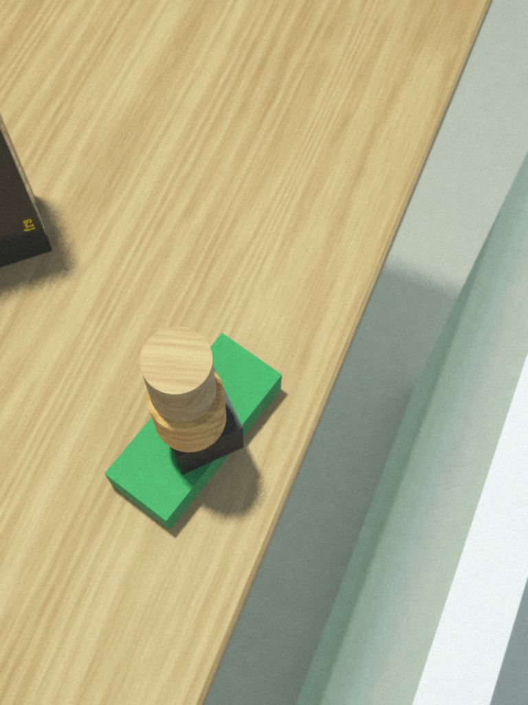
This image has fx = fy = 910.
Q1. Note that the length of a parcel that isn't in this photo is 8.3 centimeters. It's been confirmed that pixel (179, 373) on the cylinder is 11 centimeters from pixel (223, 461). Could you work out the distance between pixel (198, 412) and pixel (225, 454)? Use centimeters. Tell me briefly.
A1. It comes to 6.5 centimeters.

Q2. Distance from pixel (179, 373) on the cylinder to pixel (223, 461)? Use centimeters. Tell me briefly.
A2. 11 centimeters

